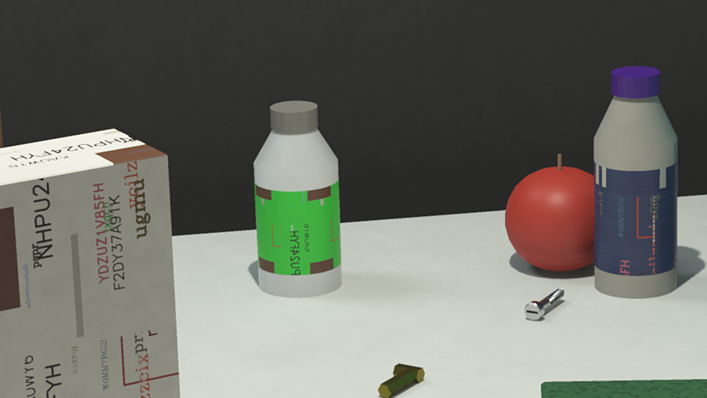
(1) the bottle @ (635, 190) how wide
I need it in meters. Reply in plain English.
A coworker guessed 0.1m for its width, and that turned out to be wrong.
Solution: 0.05m, roughly.
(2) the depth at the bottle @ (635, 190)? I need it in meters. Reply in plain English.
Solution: That's 1.73m.
